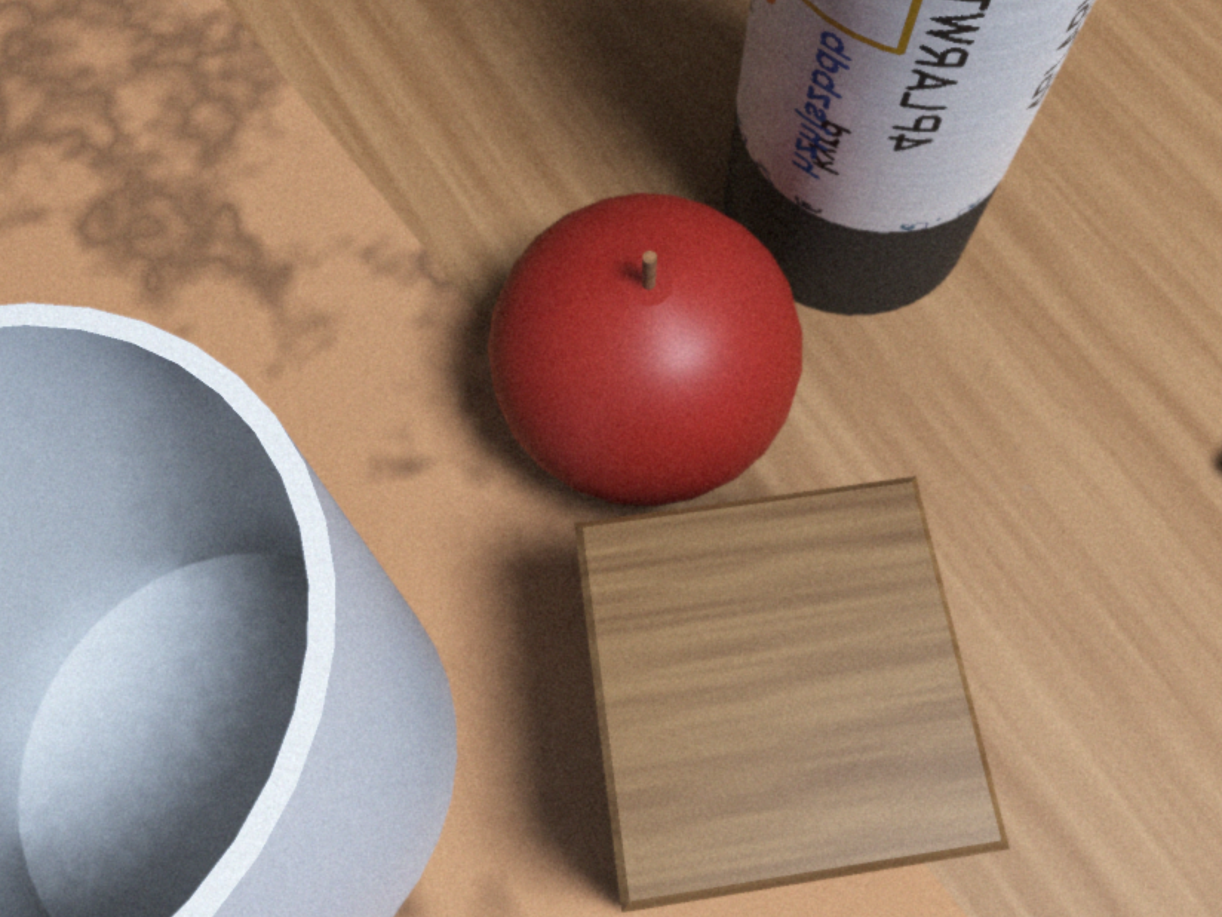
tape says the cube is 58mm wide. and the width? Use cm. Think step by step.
Physical size: about 5.8 cm, as given
So the width is 5.8 cm.
